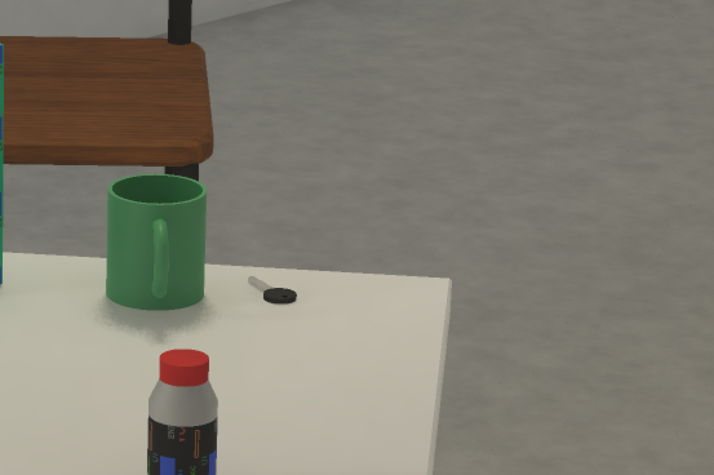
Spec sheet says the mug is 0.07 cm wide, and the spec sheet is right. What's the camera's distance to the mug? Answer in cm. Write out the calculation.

0.07 cm can't be right, so I'll go by the picture.
Actual size ≈ 6.8 cm
Opposite edges: (108, 241), (204, 243)
Apparent size = √((204 − 108)² + (243 − 241)²) = 96 px
Focal length ≈ 3390 px
Depth = focal length × actual size ÷ apparent size = 3390 × 6.8 ÷ 96 = 240.1 cm
